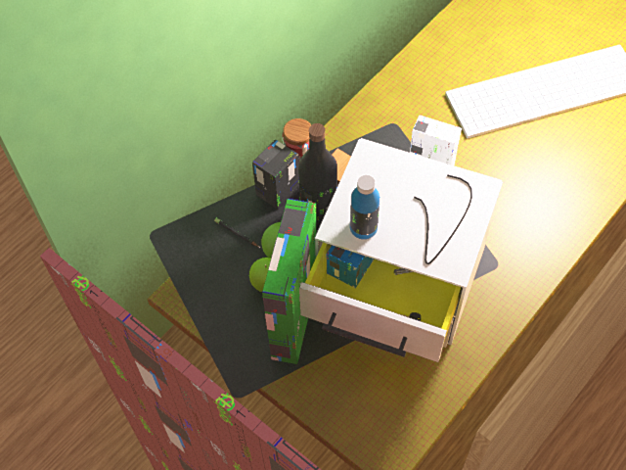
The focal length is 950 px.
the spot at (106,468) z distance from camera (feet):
9
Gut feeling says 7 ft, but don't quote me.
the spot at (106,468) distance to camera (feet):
9
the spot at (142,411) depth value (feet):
6
